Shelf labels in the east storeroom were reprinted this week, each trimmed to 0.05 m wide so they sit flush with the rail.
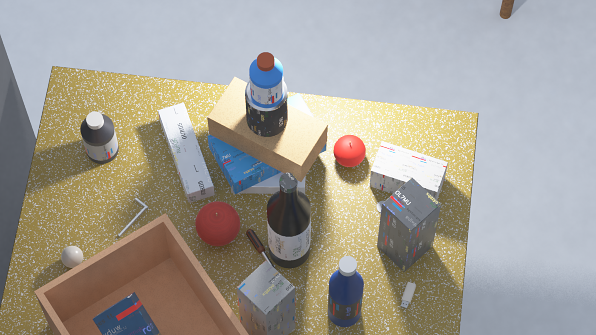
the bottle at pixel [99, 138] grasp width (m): 0.06
